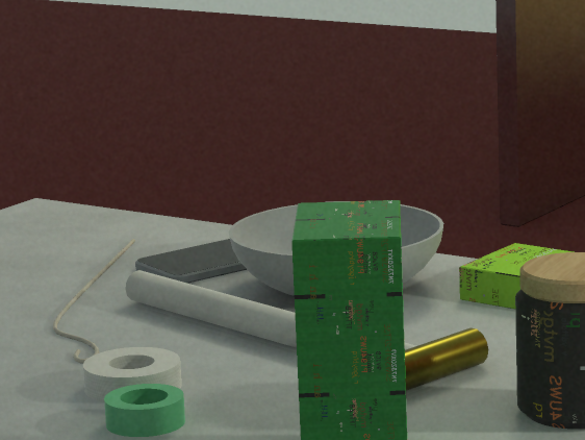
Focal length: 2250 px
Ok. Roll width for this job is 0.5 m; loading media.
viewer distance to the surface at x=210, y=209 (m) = 4.9
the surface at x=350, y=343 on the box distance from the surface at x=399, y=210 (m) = 0.1
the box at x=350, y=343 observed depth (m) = 1.3
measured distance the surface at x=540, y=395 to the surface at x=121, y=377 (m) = 0.3
